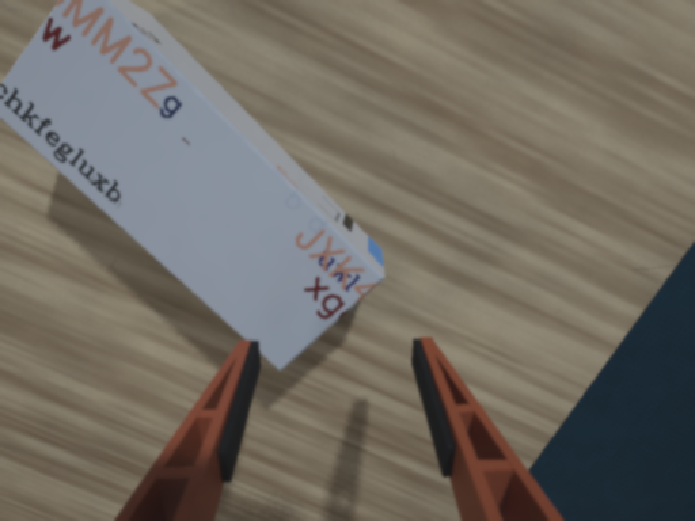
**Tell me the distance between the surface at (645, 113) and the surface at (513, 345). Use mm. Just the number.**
94

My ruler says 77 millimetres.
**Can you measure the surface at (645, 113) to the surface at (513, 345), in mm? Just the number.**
77

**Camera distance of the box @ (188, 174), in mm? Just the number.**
97

